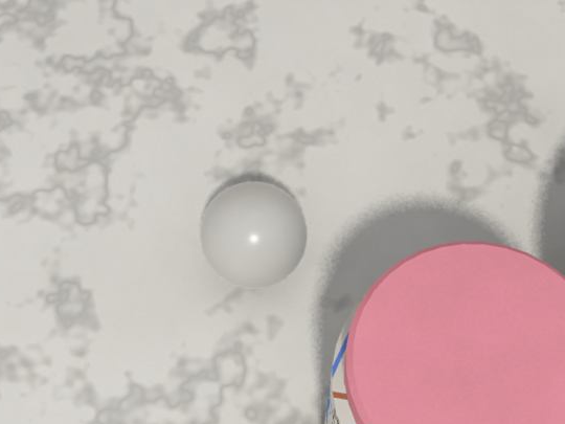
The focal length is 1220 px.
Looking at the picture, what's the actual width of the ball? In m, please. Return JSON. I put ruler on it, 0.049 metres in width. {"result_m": 0.049}
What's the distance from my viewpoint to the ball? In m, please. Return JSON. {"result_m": 0.549}
